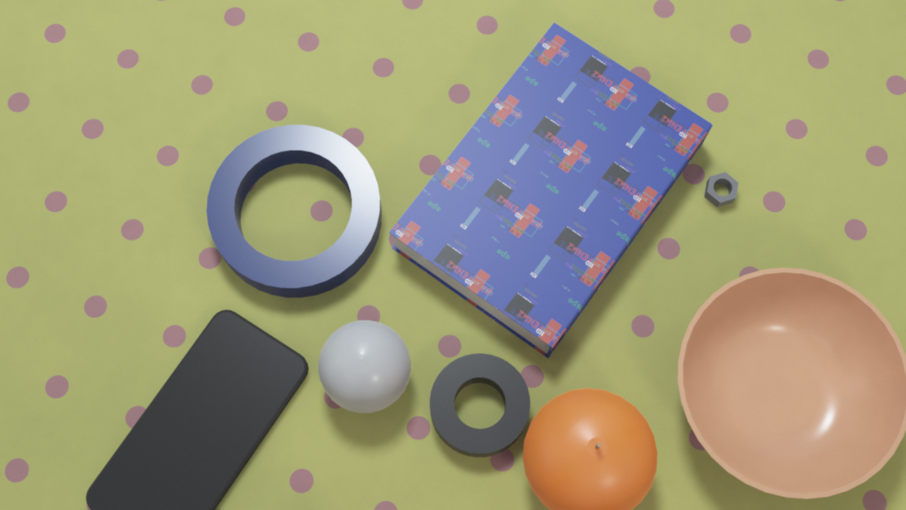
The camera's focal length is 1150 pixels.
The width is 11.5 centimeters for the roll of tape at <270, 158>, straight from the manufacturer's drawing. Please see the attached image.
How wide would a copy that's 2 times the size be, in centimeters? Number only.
23
